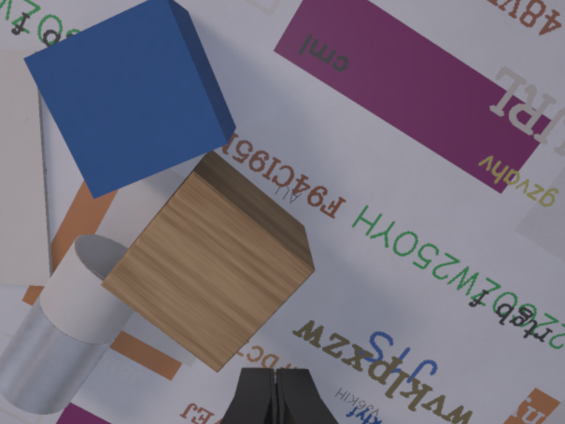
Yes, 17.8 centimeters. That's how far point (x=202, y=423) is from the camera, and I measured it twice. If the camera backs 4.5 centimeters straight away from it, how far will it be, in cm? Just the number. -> 22.3
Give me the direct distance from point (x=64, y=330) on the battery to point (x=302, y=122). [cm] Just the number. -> 9
